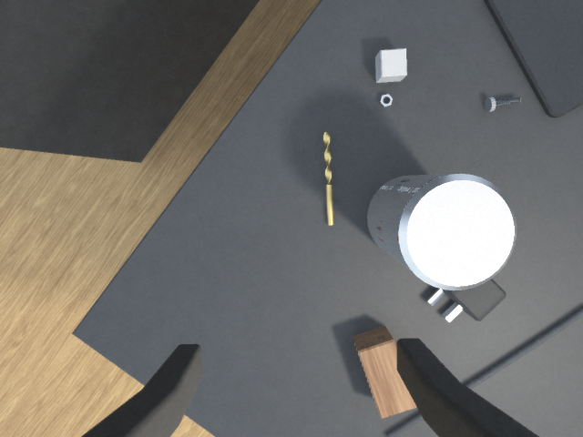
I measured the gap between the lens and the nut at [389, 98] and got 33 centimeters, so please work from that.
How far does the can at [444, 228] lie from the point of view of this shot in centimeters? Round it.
23
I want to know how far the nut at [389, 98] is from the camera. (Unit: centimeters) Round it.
33
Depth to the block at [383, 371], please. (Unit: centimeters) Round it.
32
